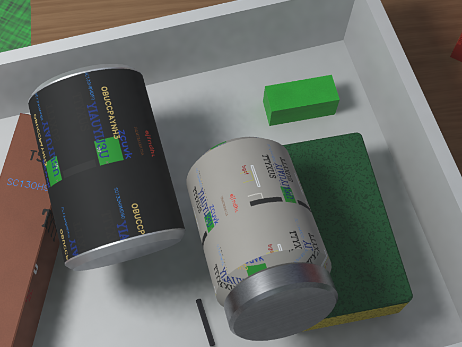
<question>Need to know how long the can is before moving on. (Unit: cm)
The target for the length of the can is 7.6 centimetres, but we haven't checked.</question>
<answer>roughly 12 centimetres</answer>
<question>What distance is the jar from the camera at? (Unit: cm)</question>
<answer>roughly 40.5 centimetres</answer>
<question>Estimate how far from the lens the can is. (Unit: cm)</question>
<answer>roughly 43.3 centimetres</answer>
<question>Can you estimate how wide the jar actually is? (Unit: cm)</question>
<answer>roughly 6.4 centimetres</answer>
